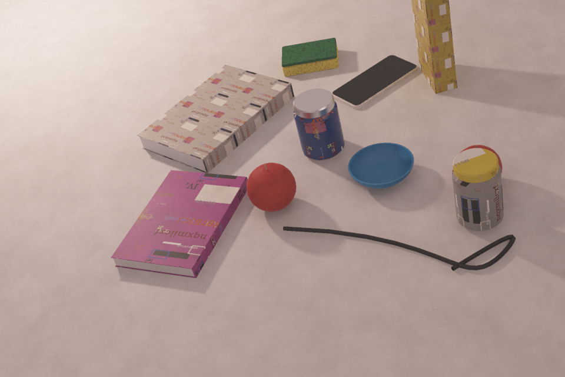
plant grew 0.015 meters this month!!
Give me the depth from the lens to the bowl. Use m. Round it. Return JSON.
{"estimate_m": 1.4}
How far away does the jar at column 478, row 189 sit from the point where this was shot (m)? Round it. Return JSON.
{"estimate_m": 1.2}
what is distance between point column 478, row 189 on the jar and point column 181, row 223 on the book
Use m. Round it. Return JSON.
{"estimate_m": 0.5}
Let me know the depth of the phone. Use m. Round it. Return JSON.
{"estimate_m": 1.6}
